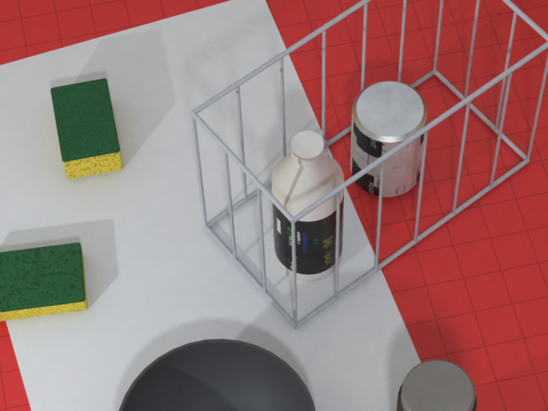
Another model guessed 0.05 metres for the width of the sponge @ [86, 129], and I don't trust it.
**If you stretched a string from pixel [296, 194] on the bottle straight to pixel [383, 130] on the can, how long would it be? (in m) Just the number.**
0.13

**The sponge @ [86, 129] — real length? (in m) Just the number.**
0.1

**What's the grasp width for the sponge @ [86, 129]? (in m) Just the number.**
0.06

